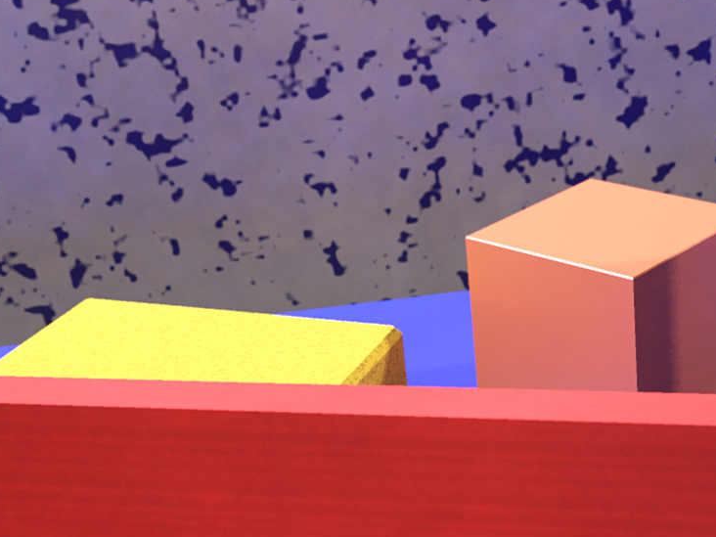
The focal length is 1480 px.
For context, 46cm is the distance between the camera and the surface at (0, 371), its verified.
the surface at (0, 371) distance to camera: 46cm.
